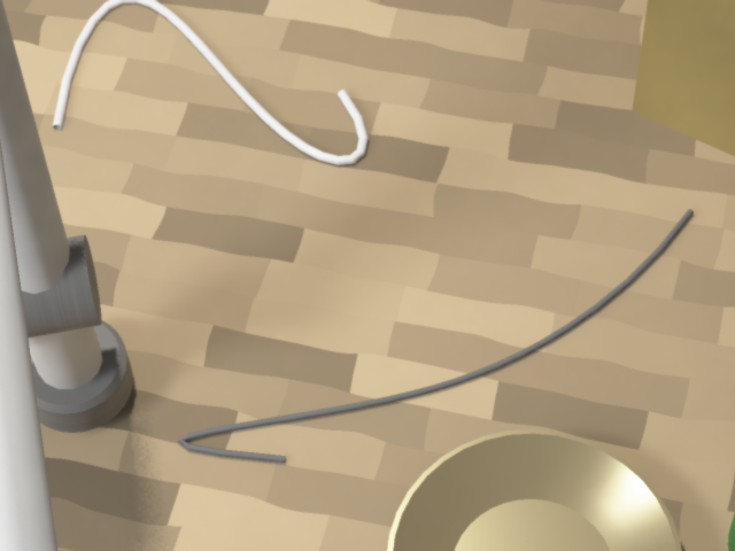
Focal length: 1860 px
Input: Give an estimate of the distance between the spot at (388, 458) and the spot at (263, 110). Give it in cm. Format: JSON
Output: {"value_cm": 28.6}
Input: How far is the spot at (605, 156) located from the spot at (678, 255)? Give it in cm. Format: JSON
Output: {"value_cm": 9.3}
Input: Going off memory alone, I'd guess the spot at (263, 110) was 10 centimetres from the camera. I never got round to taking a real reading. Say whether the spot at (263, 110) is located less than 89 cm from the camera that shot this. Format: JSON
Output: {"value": false}
